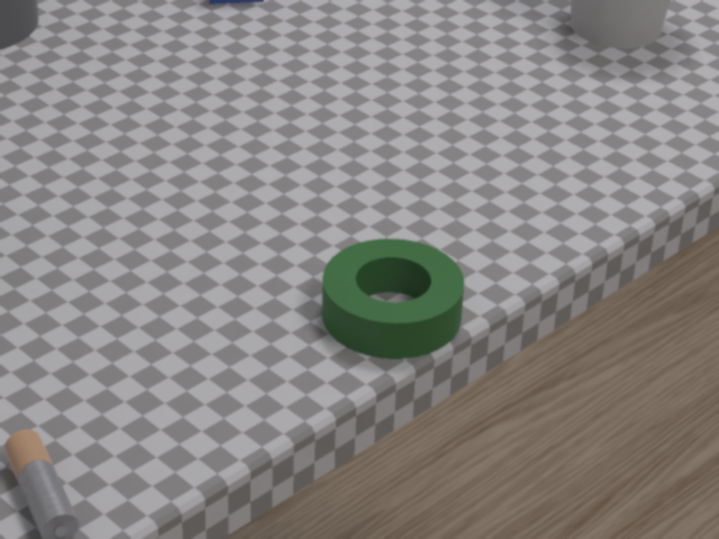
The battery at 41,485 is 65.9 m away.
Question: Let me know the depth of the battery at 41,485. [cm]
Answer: 65.9 m can't be right. It looks like about 65.9 cm.

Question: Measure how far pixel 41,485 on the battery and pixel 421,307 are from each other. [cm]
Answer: 17.8 cm.

